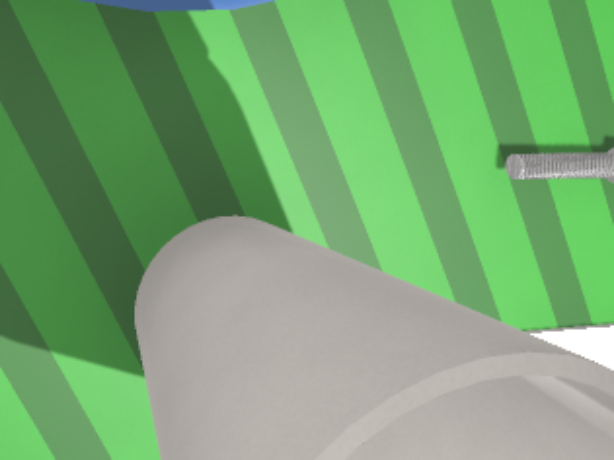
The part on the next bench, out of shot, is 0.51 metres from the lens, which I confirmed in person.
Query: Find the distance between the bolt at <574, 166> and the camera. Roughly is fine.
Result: 0.23 metres
